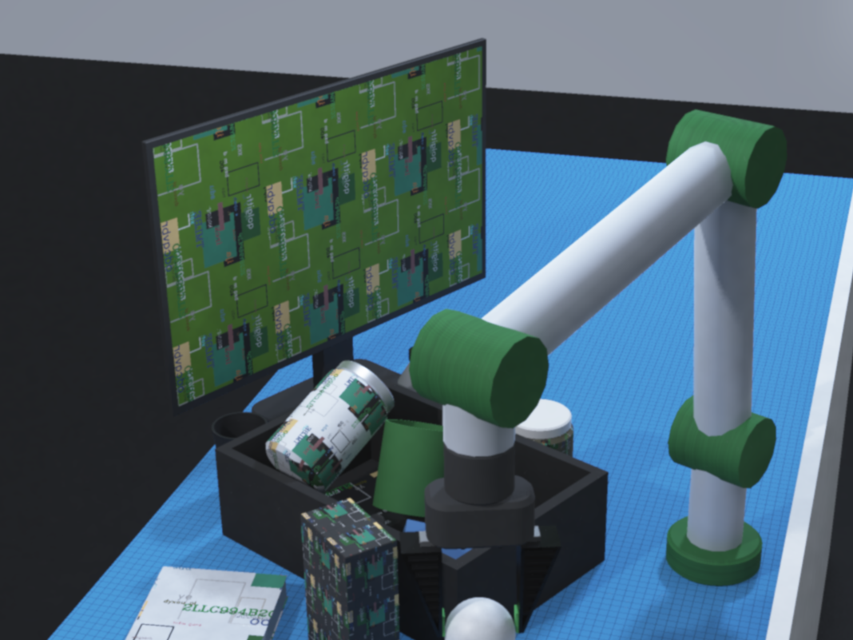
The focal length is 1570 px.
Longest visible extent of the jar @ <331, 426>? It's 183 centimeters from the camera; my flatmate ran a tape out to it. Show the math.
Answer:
Depth ≈ 183.0 cm (as stated)
Endpoints: (288, 475), (374, 375)
Apparent size = √((374 − 288)² + (475 − 375)²) = 132 px
Physical size = depth × apparent size ÷ focal length = 183.0 × 132 ÷ 1570 = 15.4 cm
